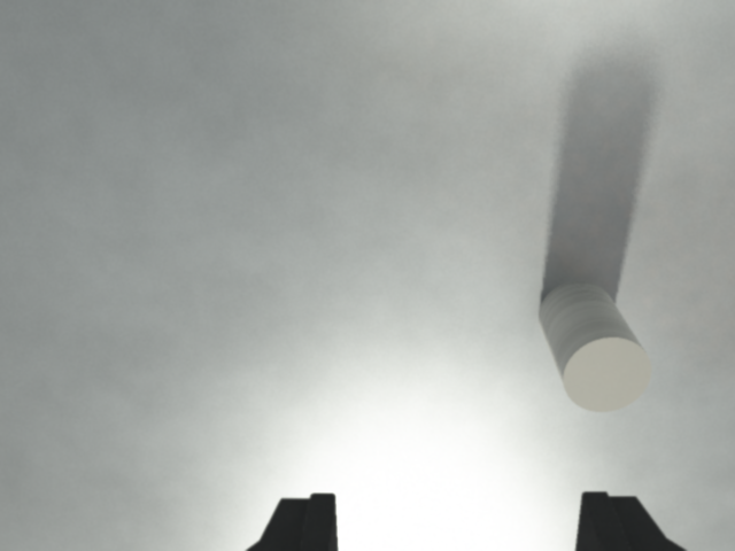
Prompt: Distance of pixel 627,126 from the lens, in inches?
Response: 9.3 inches

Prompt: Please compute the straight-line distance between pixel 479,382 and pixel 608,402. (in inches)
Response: 2.5 inches

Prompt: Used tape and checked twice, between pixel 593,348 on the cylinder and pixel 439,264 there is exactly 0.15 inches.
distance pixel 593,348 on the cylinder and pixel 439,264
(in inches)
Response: About 2.7 inches, going by the photo. Is 0.15 inches a typo?

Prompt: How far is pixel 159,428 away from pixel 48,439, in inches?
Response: 1.9 inches

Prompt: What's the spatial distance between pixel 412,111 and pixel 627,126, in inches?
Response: 3 inches

